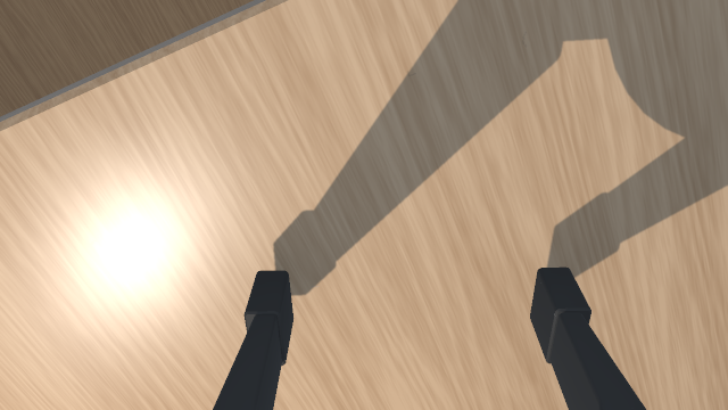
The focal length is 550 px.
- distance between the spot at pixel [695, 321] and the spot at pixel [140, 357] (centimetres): 18
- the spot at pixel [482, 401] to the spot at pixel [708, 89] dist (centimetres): 12
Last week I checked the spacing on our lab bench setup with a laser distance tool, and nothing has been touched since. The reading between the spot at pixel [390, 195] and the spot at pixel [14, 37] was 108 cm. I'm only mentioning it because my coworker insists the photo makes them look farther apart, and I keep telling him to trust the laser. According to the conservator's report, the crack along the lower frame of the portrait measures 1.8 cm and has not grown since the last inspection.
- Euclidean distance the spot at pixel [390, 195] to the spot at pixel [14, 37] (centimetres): 108
